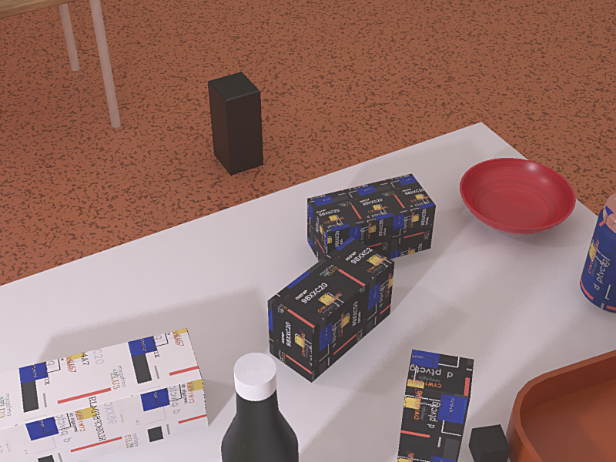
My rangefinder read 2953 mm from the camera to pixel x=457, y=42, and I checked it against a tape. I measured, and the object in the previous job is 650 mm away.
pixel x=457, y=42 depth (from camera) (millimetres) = 2953
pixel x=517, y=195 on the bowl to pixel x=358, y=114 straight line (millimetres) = 1581
